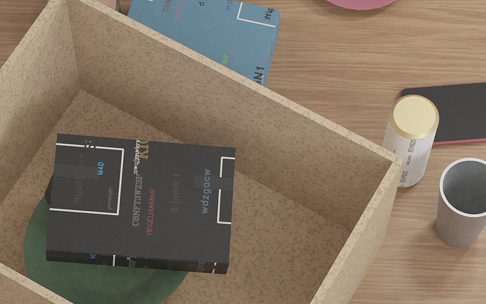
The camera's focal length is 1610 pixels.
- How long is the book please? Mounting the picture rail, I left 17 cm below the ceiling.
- 18 cm
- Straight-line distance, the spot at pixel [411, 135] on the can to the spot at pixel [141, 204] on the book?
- 30 cm
